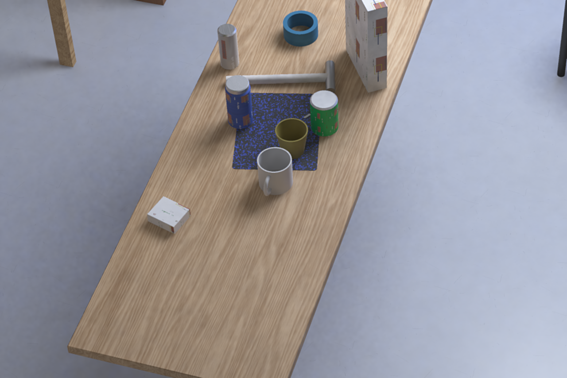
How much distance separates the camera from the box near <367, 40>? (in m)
about 4.39 meters
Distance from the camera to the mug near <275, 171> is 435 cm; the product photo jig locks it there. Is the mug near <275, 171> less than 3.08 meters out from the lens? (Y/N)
N
